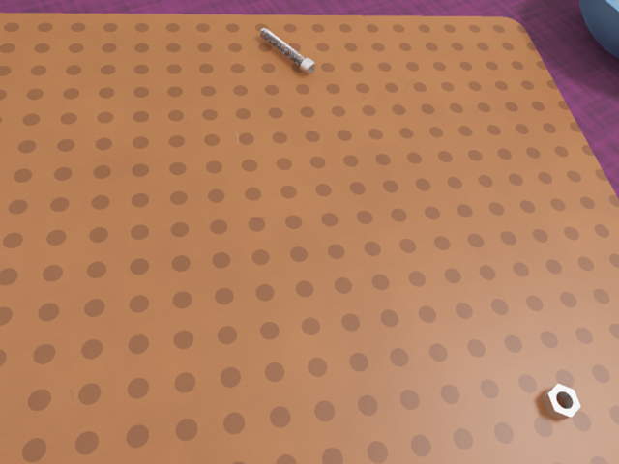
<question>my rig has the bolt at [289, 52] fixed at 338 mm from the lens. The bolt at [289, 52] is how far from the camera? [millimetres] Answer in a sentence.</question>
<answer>It's 338 mm away.</answer>
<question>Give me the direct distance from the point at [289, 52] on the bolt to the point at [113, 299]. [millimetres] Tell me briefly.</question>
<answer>Straight line: 191 mm.</answer>
